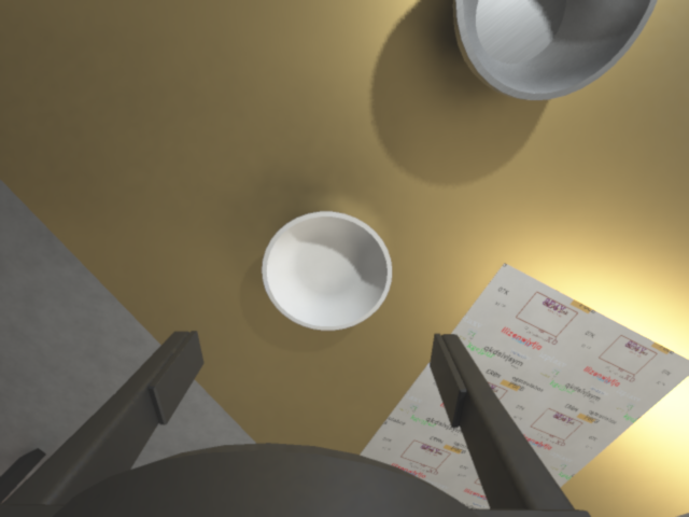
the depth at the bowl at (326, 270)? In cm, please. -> 21.5 cm
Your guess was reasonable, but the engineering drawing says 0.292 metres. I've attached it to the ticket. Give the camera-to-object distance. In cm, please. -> 29.2 cm
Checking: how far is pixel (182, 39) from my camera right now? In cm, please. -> 22.7 cm
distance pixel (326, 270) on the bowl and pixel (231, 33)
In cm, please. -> 20.3 cm
